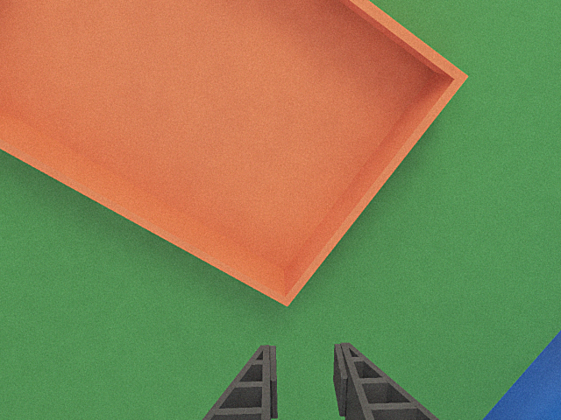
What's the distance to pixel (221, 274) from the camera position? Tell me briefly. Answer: Roughly 0.3 m from the viewpoint.
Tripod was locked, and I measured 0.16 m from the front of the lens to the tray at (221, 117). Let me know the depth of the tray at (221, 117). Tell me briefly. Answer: 0.16 m.
